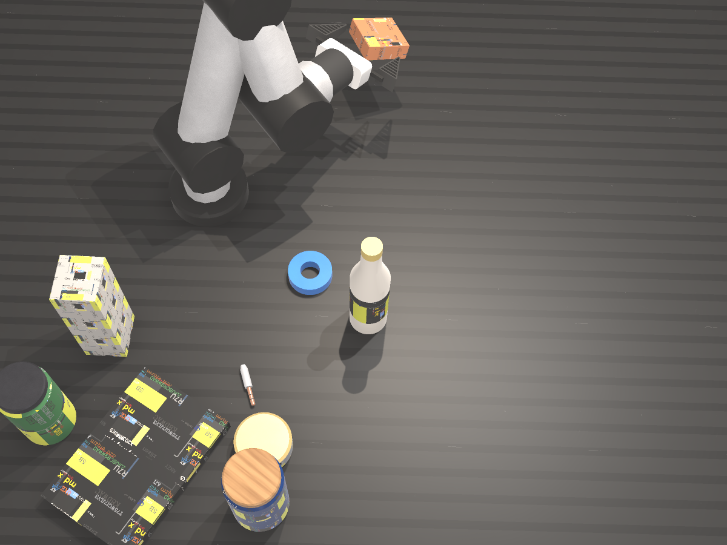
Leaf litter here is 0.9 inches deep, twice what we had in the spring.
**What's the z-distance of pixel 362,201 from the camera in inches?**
Pixel 362,201 sits about 60 inches away.

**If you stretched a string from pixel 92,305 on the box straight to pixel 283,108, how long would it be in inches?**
That's roughly 15.1 inches.

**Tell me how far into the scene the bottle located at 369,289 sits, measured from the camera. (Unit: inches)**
Estimated at 50.3 inches.

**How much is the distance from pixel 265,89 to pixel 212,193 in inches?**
The distance is about 10 inches.

